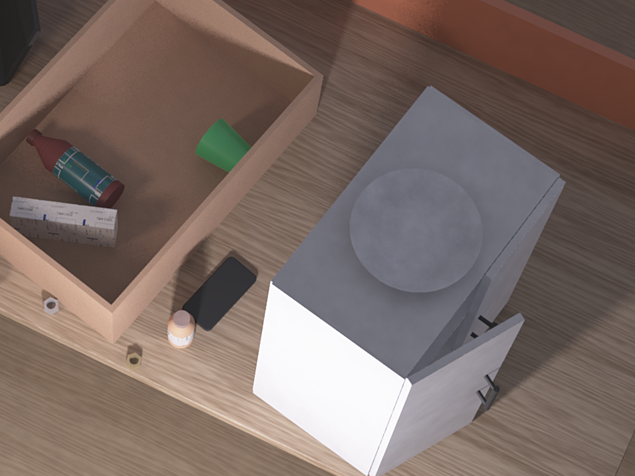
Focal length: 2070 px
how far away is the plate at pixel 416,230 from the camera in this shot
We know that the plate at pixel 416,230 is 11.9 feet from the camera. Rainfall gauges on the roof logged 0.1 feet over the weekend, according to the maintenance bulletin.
11.9 feet.
